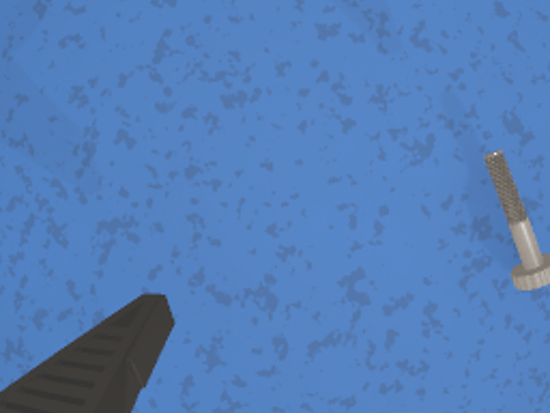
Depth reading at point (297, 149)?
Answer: 12.8 centimetres.
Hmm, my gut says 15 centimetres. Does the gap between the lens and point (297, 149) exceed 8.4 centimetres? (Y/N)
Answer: Y.
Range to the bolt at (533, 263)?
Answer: 11.7 centimetres.
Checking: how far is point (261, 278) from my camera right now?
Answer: 13 centimetres.
